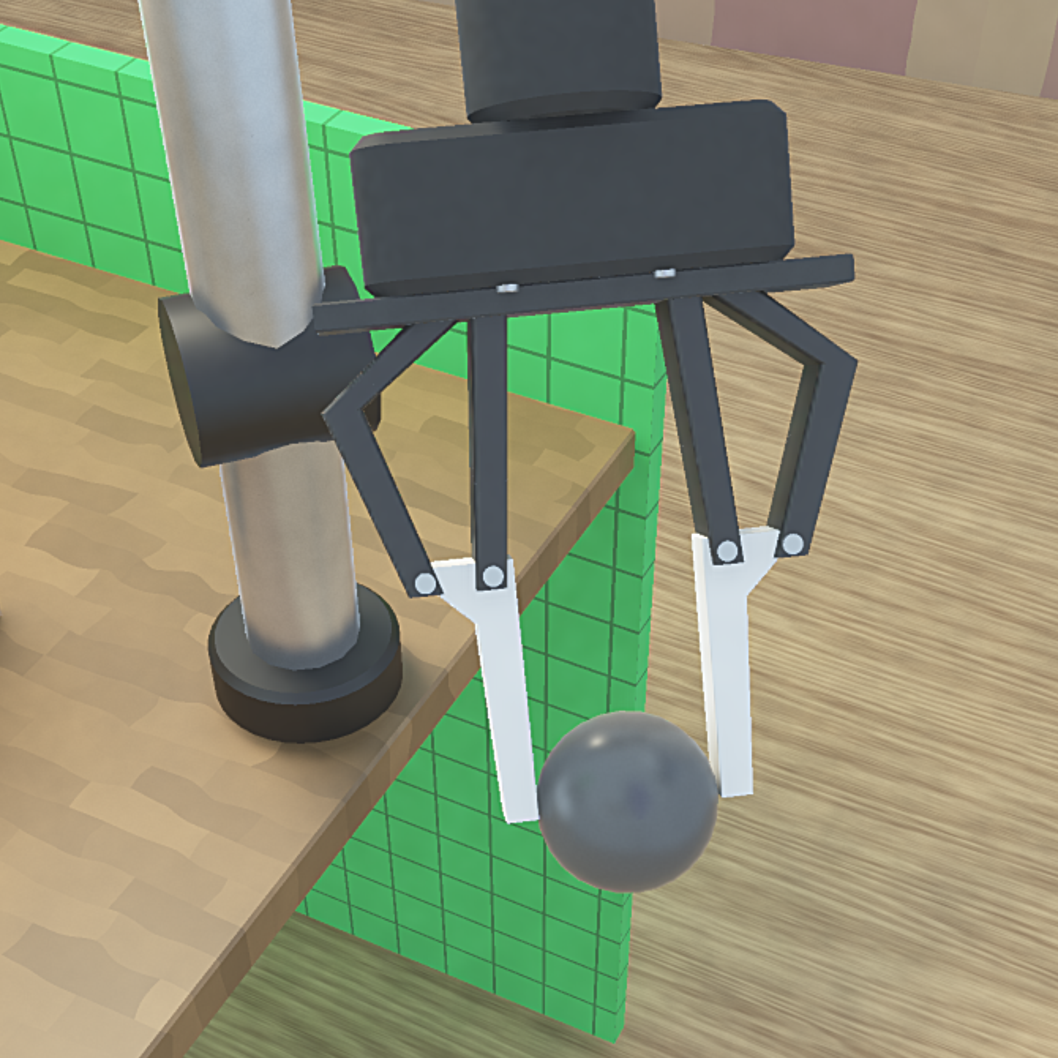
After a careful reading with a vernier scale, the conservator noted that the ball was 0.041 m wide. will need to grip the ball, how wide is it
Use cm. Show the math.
Actual size ≈ 4.1 cm (as stated)
There's nothing to calculate: the width is 4.1 cm.
